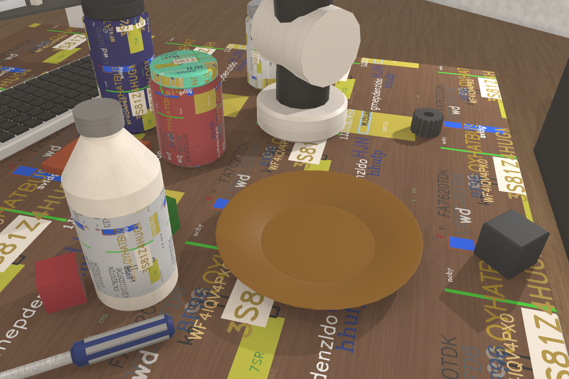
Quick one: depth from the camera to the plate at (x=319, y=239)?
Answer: 17.5 inches
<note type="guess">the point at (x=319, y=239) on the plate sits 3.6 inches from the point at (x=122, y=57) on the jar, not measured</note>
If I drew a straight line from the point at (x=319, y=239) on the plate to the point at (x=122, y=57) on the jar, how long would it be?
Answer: 11.6 inches
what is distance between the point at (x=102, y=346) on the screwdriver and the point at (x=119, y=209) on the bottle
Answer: 3.8 inches
